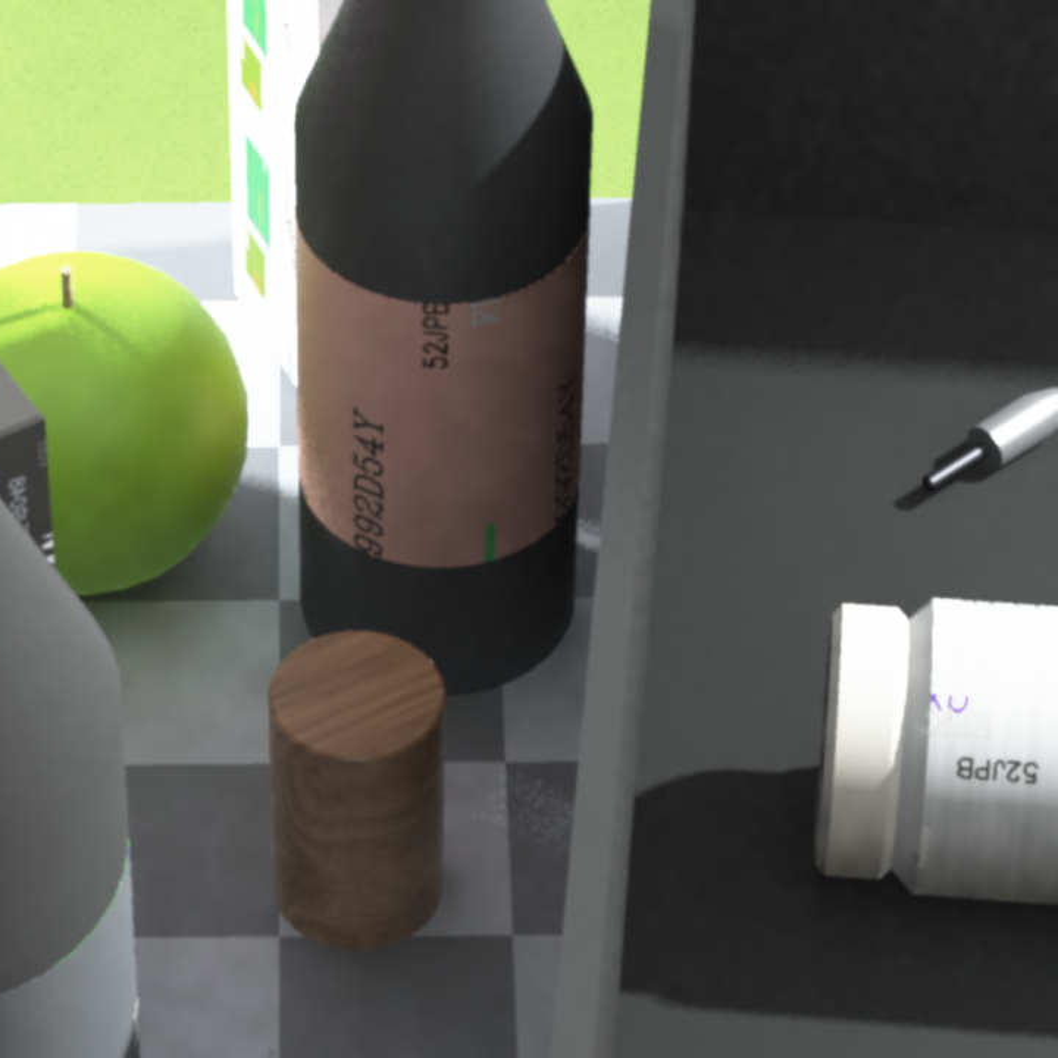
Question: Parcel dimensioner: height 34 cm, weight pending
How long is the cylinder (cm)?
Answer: 6.8

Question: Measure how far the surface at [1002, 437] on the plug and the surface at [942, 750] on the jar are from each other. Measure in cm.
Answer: 14

